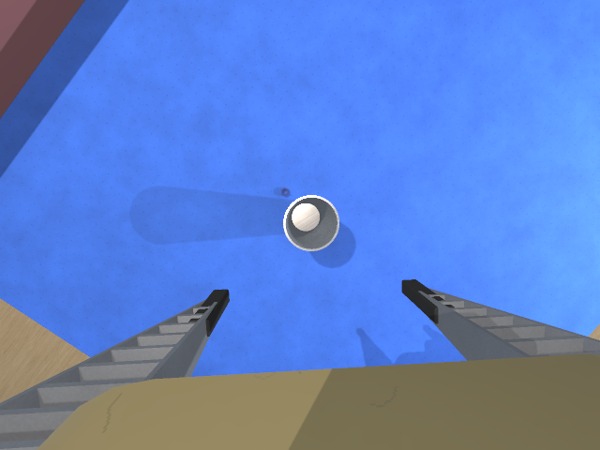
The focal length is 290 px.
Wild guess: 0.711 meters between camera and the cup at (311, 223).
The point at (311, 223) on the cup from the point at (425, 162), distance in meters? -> 0.224 meters.
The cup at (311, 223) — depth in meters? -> 0.497 meters.
